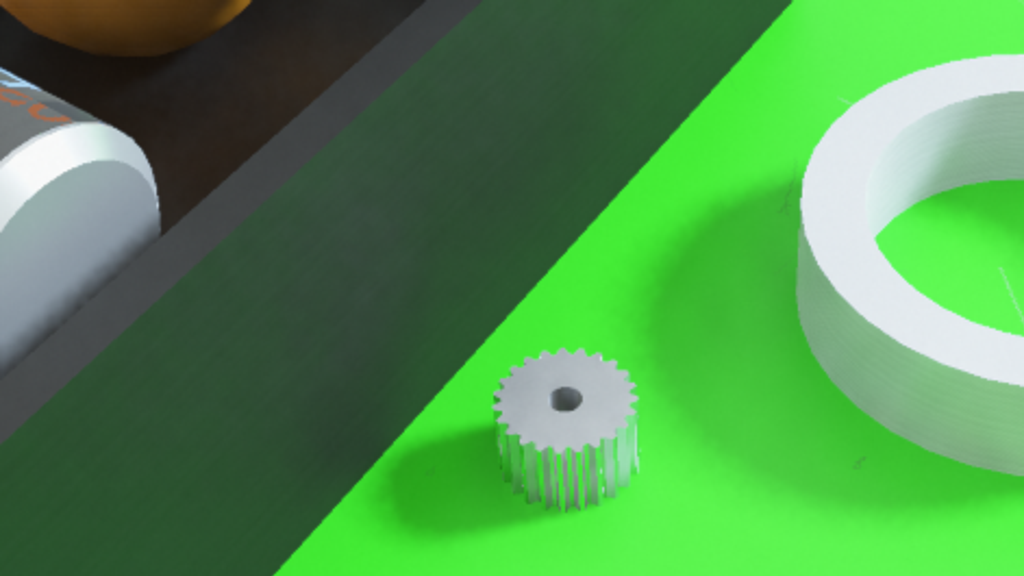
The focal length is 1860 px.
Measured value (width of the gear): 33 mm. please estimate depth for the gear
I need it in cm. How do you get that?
Physical size: about 3.3 cm, as given
Endpoints: (496, 430), (638, 430)
Apparent size = 638 - 496 = 142 px
Depth = focal length * physical size / apparent size = 1860 * 3.3 / 142 = 43.2 cm
